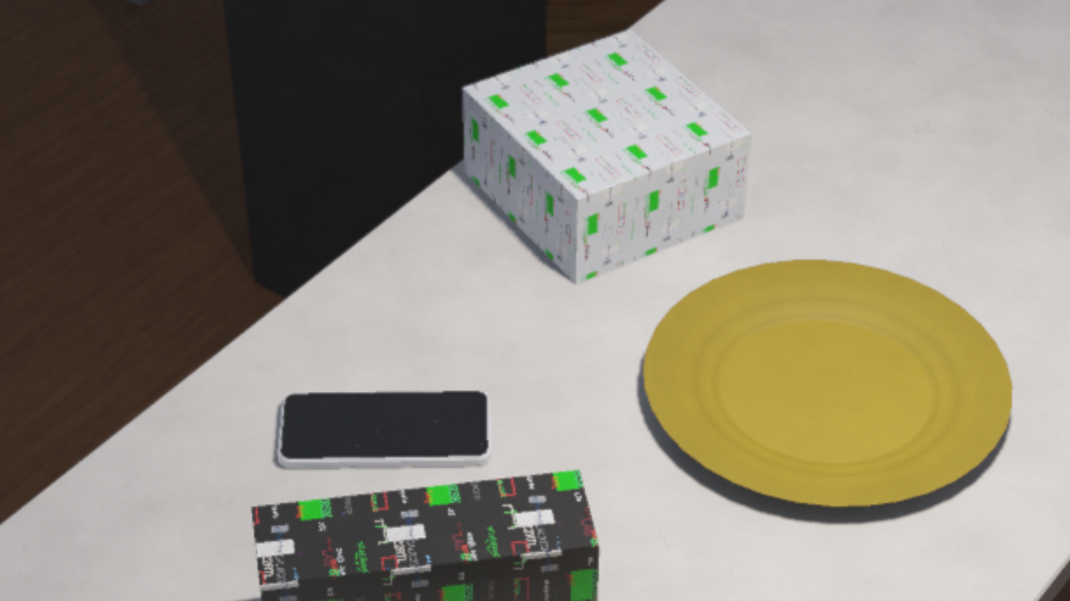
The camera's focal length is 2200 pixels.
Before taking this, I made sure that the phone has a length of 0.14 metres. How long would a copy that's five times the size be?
0.7 metres
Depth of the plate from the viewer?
1.52 metres
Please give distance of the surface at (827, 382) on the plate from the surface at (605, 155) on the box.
0.23 metres
